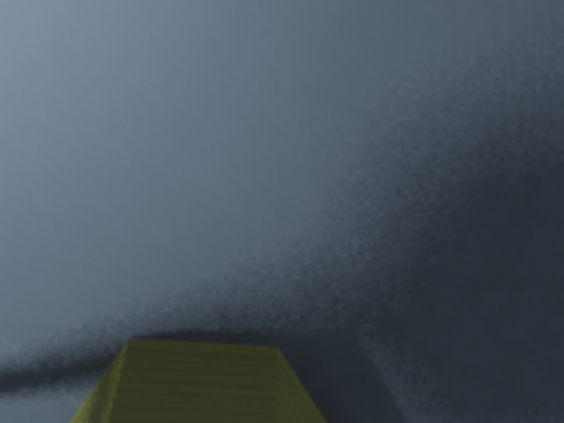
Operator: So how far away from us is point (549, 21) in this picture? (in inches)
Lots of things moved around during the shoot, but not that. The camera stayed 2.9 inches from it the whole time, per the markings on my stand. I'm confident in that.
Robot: 2.9 inches
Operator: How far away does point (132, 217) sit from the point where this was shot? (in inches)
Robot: Roughly 3.3 inches
